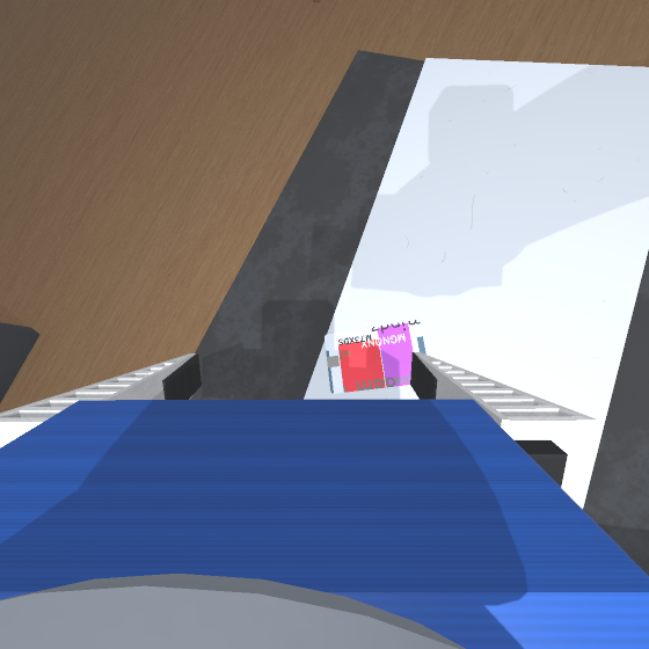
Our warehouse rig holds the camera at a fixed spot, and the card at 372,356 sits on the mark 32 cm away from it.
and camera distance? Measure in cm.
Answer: 32 cm
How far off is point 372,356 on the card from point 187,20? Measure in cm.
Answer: 256.9 cm
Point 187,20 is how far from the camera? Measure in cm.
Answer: 185.7 cm
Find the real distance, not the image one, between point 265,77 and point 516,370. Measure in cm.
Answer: 194.5 cm
